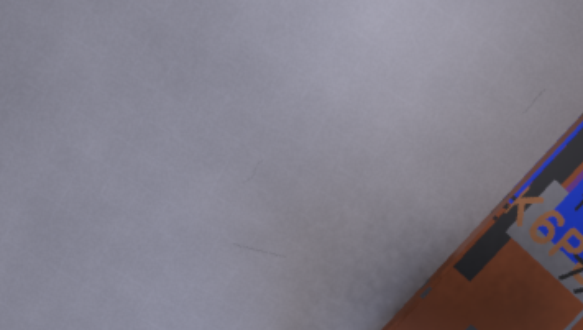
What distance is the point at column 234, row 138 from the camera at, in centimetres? ~17cm.
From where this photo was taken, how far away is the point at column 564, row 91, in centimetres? ~15cm.
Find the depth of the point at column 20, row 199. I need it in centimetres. ~19cm.
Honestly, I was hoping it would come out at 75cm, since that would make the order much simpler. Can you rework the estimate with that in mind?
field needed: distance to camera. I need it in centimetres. ~19cm.
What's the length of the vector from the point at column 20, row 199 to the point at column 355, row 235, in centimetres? ~9cm.
